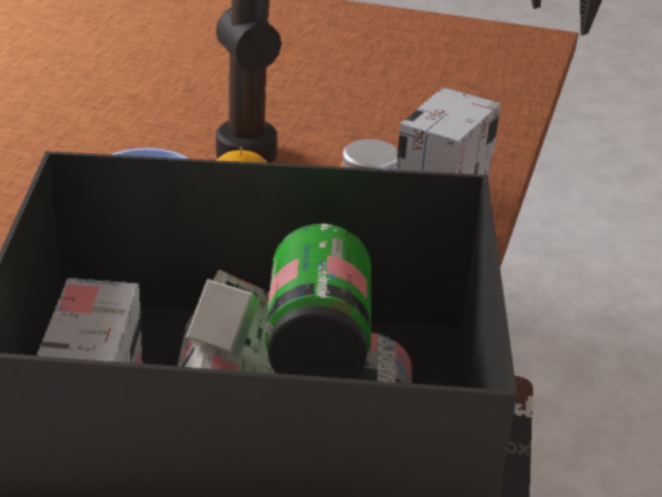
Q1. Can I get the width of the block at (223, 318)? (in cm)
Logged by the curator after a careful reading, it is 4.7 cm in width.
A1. 4.7 cm

